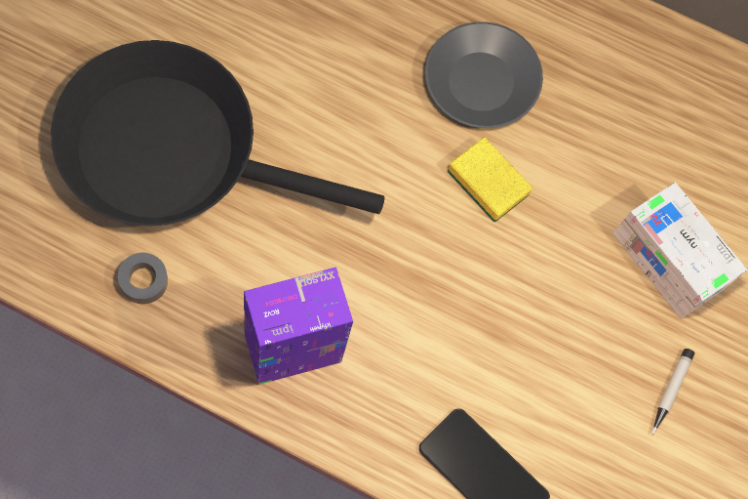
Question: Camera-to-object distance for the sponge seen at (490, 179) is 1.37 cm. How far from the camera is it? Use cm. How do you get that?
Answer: 1.37 cm can't be right, so I'll go by the picture.
Real size ≈ 8.8 cm
Endpoints: (464, 152), (514, 206)
Apparent size = √((514 - 464)² + (206 - 152)²) = 74 px
Focal length ≈ 1160 px
Distance from the camera = focal length · real size / apparent size = 1160 · 8.8 / 74 = 137.9 cm
